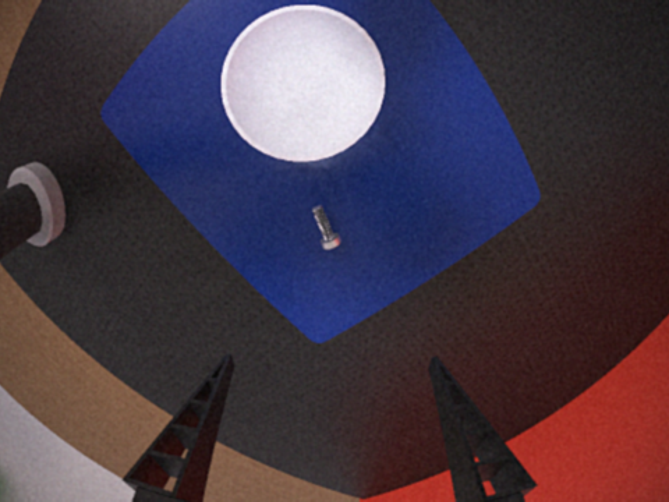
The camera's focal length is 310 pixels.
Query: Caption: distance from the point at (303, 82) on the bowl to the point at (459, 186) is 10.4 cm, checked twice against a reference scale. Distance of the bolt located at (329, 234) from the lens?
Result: 17.4 cm
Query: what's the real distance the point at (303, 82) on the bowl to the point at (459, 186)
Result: 10.4 cm
